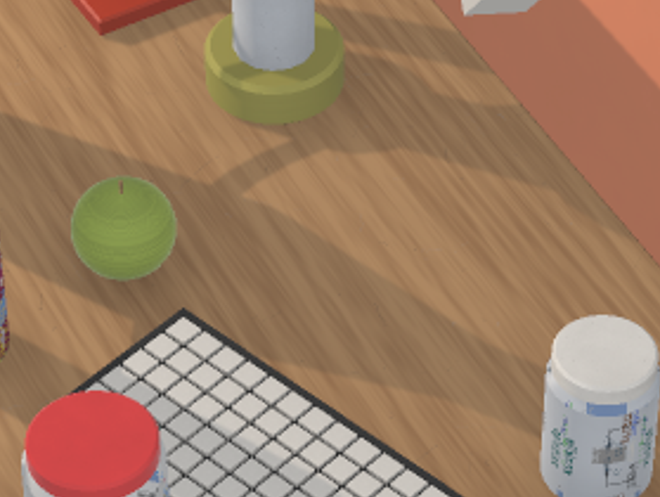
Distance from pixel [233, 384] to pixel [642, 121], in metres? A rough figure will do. roughly 0.6 metres
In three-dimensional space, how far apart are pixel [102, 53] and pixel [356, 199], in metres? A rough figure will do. roughly 0.2 metres
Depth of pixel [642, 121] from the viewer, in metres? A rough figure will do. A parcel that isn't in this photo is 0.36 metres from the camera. roughly 2.4 metres
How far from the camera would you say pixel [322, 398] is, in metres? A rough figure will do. roughly 2 metres
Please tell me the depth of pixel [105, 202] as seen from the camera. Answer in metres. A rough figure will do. roughly 2 metres
